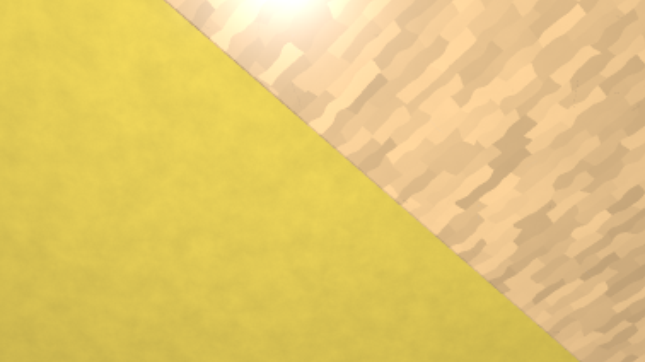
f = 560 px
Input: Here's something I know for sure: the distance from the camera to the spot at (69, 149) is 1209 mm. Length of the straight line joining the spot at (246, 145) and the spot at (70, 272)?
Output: ~555 mm
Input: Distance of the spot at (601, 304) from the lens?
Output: ~554 mm
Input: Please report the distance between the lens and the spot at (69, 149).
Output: 1209 mm
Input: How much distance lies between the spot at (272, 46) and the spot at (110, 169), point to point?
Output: ~905 mm
